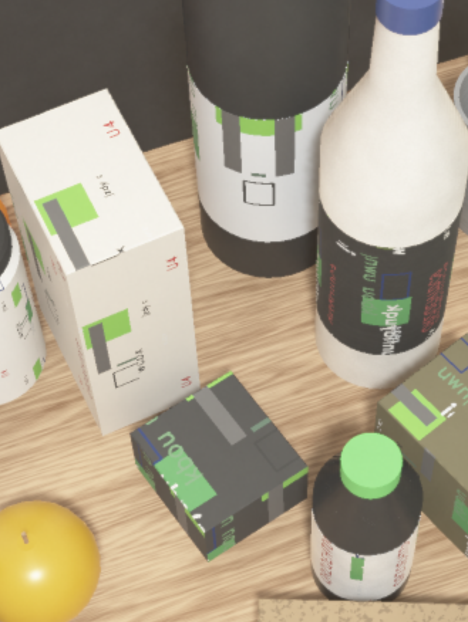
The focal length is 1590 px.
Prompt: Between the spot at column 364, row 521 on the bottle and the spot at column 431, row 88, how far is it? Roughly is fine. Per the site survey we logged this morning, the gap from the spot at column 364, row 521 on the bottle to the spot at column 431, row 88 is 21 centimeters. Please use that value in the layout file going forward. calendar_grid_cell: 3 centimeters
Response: You said it's 21 centimeters.

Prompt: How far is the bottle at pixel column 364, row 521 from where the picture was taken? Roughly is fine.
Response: The camera is 78 centimeters from the bottle at pixel column 364, row 521.

